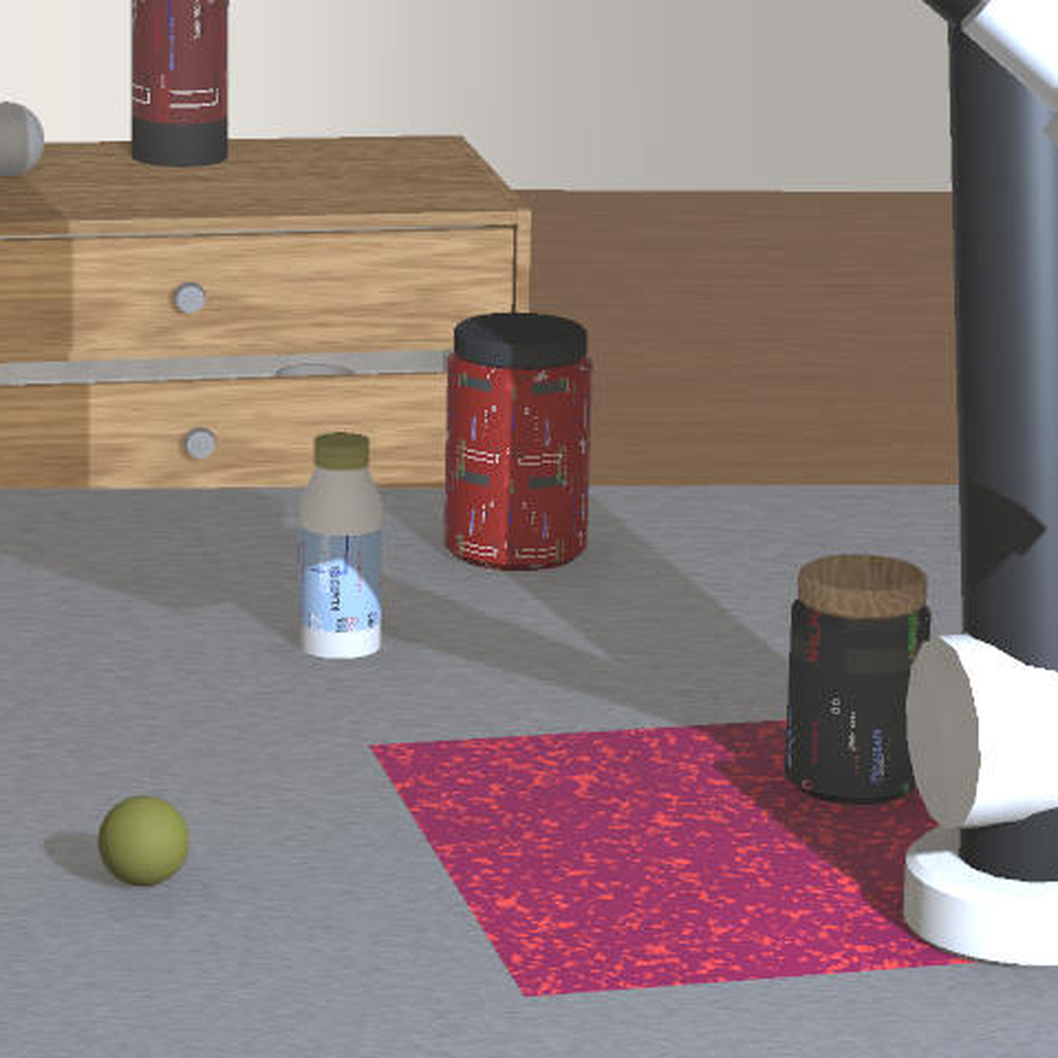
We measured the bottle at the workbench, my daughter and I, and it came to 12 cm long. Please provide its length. 12 cm
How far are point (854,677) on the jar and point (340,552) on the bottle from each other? 33 cm
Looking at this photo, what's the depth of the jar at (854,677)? 233 cm
